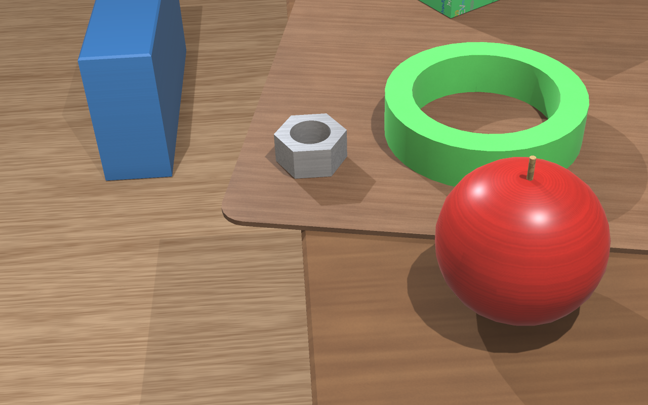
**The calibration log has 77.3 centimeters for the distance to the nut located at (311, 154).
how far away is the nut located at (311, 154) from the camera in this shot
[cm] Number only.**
77.3

